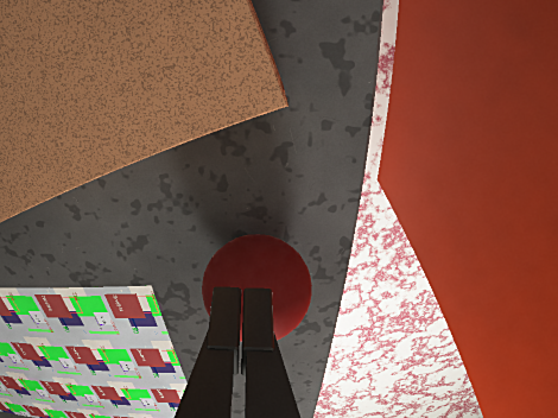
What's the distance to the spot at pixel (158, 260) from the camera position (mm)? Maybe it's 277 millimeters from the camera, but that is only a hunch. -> approximately 223 millimeters
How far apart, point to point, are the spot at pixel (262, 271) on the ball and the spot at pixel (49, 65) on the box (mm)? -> approximately 126 millimeters
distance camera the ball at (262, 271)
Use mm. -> approximately 175 millimeters
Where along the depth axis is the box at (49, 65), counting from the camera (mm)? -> approximately 125 millimeters
